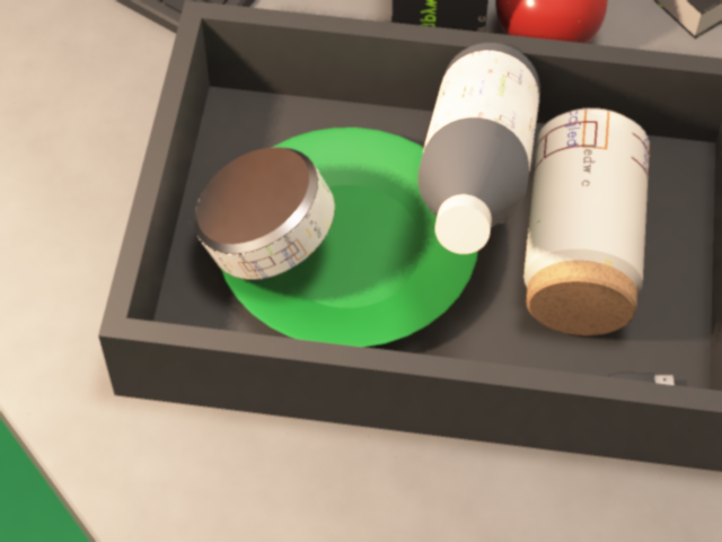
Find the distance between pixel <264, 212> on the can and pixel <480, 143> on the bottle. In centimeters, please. 14.6 centimeters
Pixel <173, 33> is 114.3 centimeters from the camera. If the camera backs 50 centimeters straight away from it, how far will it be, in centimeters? 164.3 centimeters
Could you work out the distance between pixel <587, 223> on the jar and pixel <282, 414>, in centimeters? 22 centimeters
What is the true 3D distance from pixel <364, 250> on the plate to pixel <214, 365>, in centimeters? 15.2 centimeters
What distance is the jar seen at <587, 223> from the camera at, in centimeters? 96.6 centimeters
